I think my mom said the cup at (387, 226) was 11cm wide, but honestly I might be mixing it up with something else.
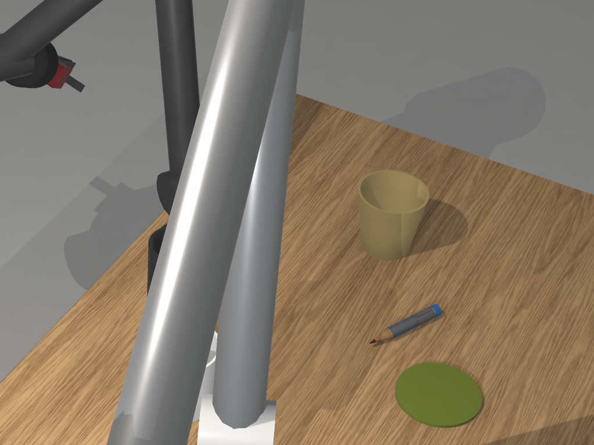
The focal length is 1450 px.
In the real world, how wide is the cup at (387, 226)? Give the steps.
Depth: about 179.5 cm
Edges: (359, 214), (422, 214)
Size in pixels = 422 - 359 = 63 px
True size = depth * size in pixels / focal length = 179.5 * 63 / 1450 = 7.8 cm
